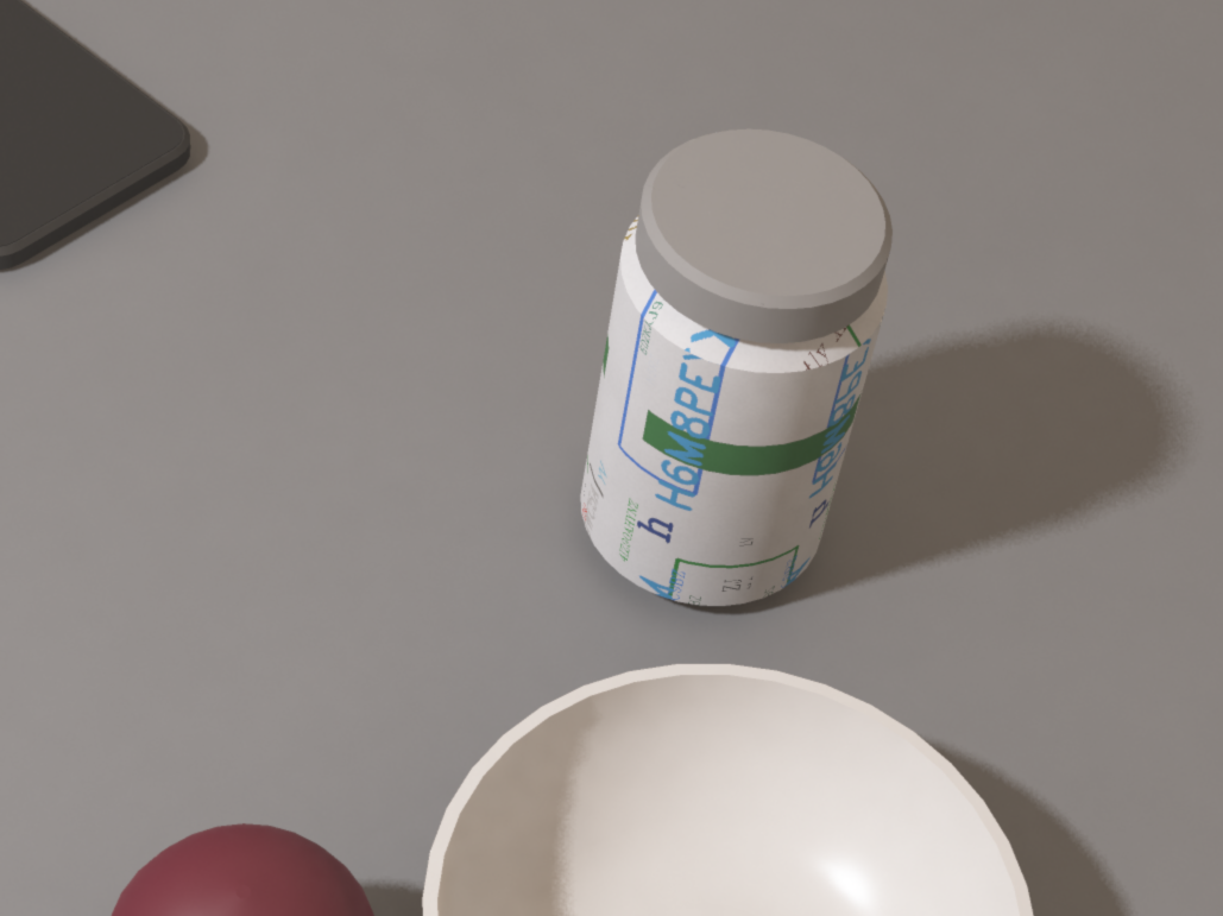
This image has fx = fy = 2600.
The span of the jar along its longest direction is 11.9 centimeters.
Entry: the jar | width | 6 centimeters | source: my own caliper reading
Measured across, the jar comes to 6 centimeters.
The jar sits 57.3 centimeters from the camera.
